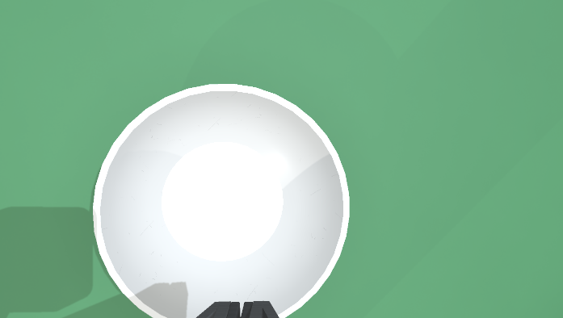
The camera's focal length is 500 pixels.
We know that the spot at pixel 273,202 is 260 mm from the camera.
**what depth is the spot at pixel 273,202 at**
260 mm

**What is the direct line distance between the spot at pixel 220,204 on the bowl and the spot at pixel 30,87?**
108 mm

